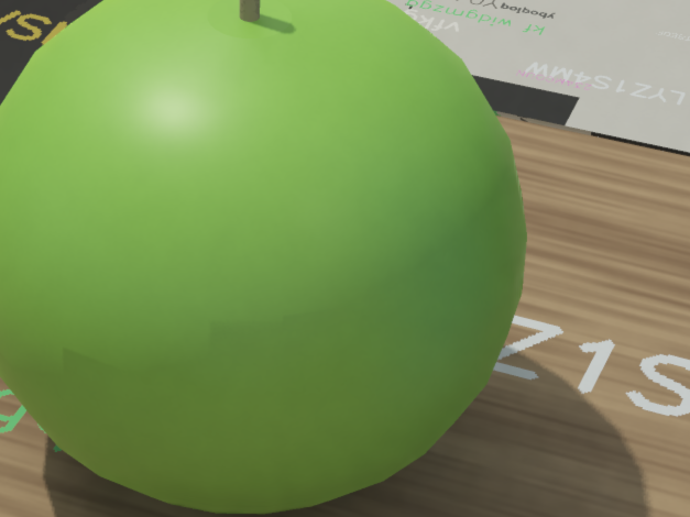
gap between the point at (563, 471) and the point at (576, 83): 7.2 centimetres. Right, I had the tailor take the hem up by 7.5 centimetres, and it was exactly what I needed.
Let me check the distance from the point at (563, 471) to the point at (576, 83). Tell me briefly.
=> 7.2 centimetres
